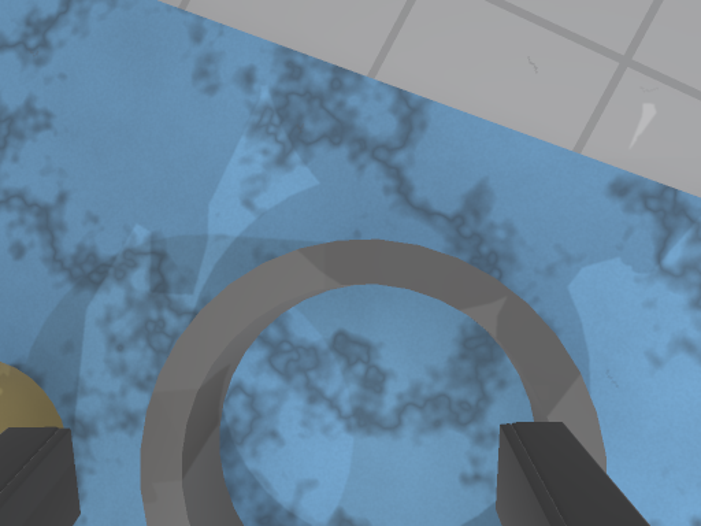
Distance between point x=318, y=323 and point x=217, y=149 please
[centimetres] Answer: 5
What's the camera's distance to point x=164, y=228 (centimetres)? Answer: 15.7
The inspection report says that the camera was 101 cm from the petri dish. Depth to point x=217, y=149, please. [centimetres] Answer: 15.6
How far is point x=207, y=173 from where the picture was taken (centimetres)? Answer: 15.6
